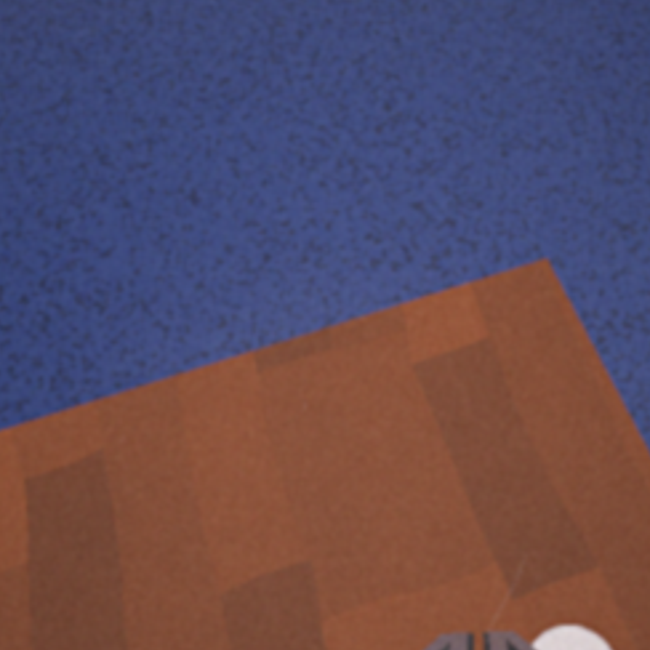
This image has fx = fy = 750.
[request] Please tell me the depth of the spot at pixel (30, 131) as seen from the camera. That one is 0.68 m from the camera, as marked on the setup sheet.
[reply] 0.68 m.
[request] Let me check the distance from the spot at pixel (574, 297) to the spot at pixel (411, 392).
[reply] Around 0.13 m.
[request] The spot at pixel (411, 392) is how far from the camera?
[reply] Around 0.48 m.
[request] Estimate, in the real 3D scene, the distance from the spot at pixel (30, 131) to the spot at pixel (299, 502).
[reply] Around 0.4 m.
